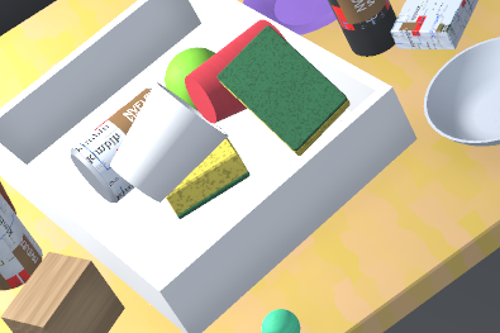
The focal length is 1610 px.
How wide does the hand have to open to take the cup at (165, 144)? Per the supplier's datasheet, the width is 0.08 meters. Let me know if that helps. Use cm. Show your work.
Physical span = 8.0 cm, as given
Answer: 8.0 cm
